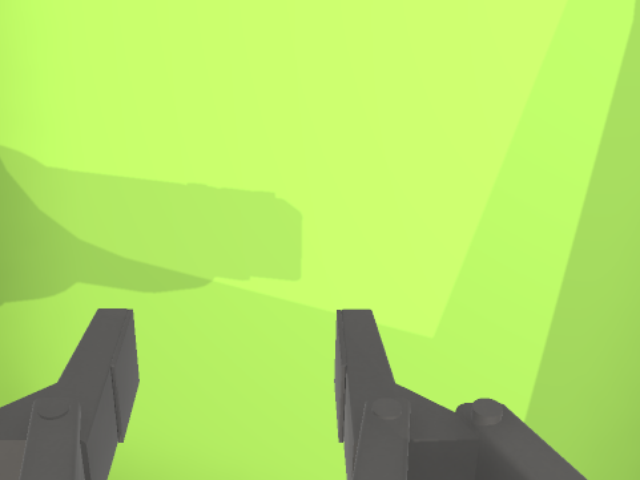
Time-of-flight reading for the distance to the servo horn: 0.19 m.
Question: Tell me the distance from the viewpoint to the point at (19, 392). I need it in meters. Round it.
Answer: It's about 0.29 m away.

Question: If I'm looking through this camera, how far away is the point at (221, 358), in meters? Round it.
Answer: Close to 0.25 m.

